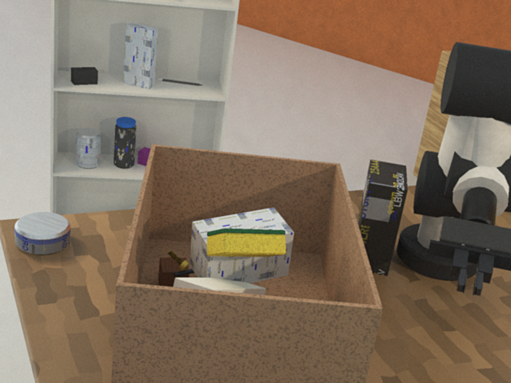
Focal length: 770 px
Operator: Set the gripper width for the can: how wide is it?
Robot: 3.2 in
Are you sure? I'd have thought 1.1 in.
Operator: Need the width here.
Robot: 3.2 in
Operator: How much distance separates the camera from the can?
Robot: 46.7 in
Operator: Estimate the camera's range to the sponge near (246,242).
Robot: 38.1 in
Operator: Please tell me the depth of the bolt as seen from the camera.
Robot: 43.8 in
